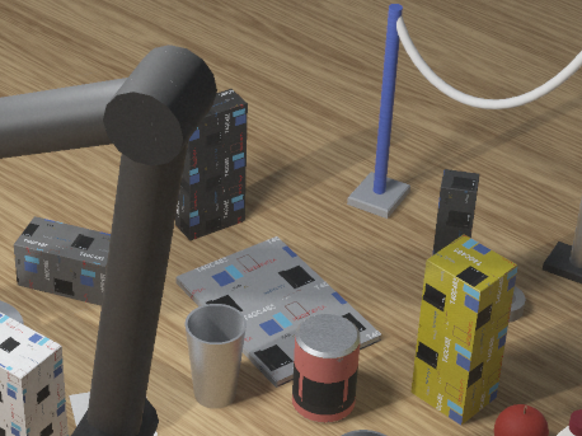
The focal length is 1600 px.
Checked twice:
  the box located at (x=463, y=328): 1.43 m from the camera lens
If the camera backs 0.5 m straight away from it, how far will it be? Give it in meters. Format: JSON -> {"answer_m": 1.93}
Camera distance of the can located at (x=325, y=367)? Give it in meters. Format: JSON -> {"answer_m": 1.44}
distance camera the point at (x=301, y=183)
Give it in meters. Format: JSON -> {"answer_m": 1.78}
